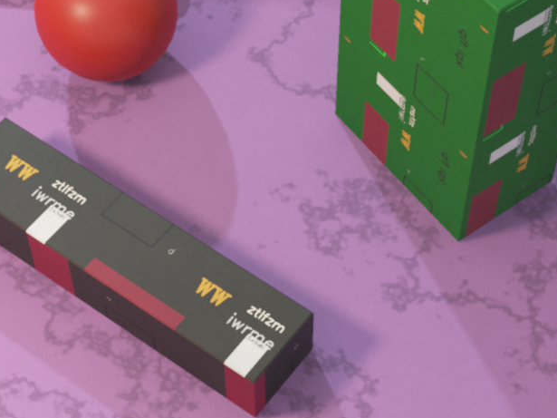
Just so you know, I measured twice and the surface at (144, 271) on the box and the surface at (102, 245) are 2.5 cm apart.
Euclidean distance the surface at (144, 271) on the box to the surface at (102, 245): 2.5 cm.
